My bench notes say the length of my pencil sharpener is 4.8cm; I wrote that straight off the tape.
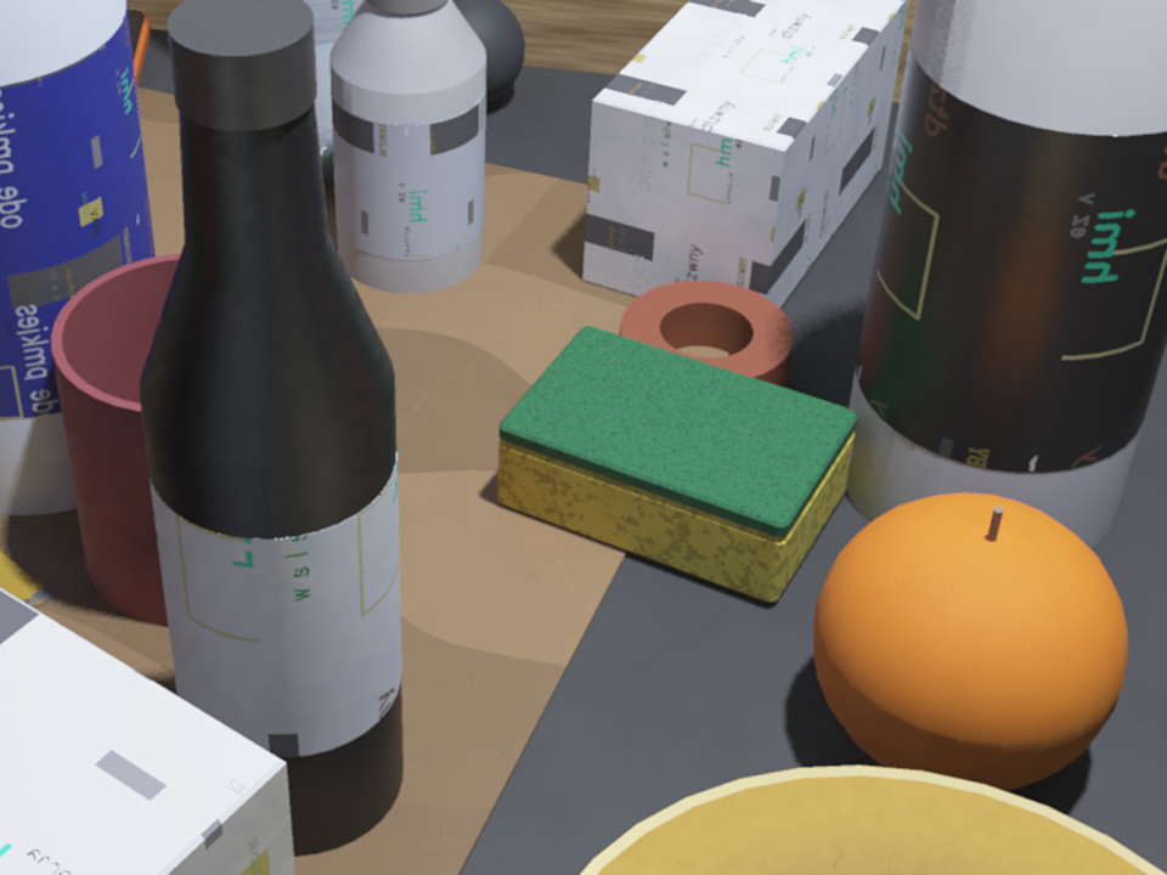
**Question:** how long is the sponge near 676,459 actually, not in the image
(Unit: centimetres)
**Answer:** close to 10.3cm

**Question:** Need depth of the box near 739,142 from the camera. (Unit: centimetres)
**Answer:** About 65.6cm.

